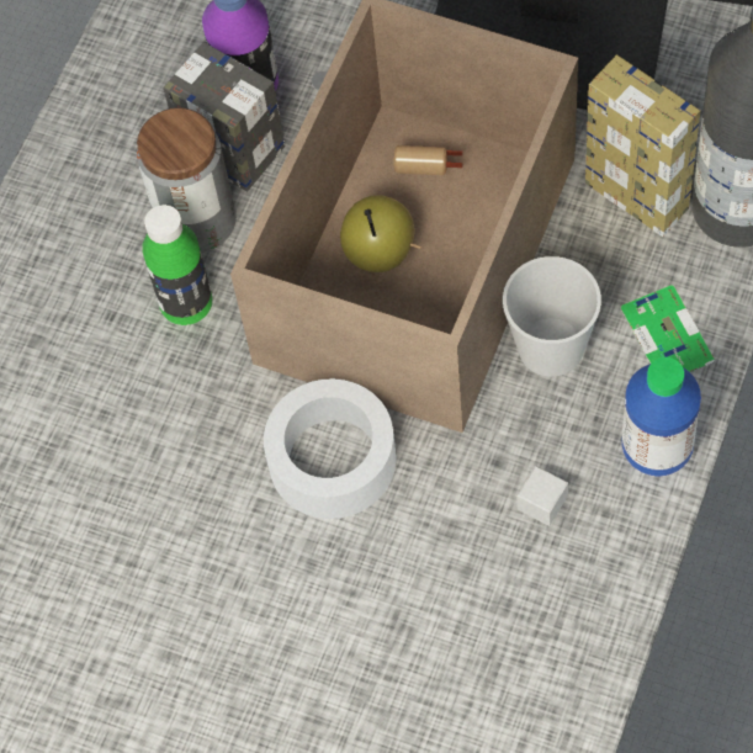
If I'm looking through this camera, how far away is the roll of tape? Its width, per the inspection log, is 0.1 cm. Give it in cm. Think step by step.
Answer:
0.1 cm can't be right, so I'll go by the picture.
Actual span ~ 10.9 cm
Endpoints: (268, 464), (392, 433)
Span in pixels = sqrt((392 - 268)**2 + (464 - 433)**2) = 128 px
Focal length ~ 2280 px
Distance from the camera = focal length * actual span / span in pixels = 2280 * 10.9 / 128 = 194.2 cm
